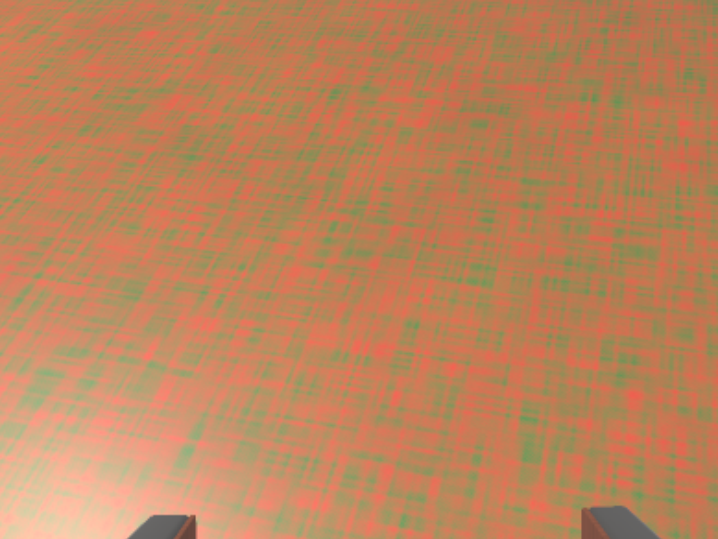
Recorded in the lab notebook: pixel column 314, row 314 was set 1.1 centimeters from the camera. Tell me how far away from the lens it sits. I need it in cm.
About 25.5 centimeters, going by the photo. Is 1.1 centimeters a typo?
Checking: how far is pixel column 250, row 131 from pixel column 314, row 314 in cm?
10.8 centimeters
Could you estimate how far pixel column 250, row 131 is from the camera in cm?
32.9 centimeters
